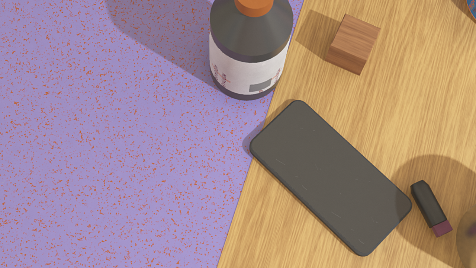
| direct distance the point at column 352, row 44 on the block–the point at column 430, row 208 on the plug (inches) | 6.2 |
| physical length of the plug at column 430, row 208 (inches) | 2 |
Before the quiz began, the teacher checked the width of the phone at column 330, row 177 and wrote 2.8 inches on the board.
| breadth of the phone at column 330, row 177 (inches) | 2.8 |
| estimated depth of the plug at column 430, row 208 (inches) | 25.6 |
